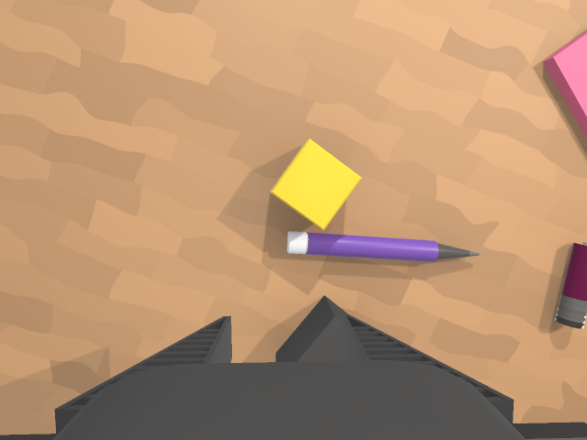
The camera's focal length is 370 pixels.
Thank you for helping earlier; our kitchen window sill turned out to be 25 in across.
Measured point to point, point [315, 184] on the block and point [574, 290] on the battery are 7 in apart.
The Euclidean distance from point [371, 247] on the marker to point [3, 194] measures 8 in.
